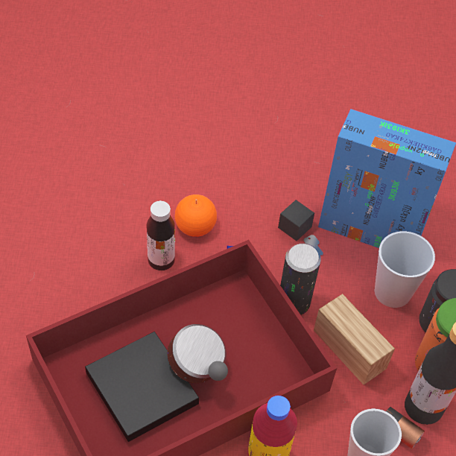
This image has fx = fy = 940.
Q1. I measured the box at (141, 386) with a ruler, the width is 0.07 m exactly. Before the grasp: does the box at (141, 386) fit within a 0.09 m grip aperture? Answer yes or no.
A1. Yes.

